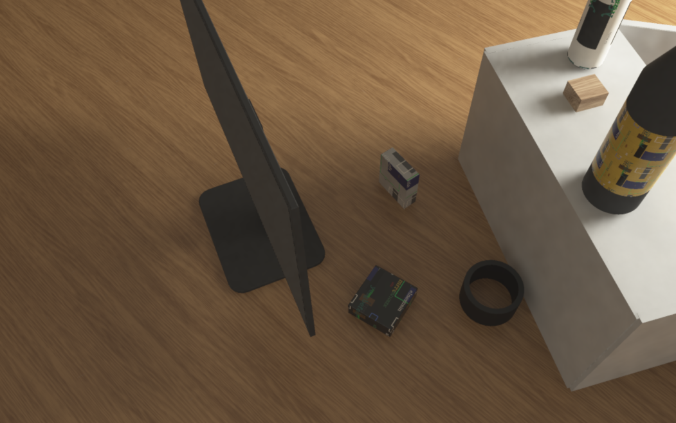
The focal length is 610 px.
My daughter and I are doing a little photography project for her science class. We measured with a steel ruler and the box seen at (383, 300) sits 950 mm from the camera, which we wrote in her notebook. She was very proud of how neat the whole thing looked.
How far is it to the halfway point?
475 mm
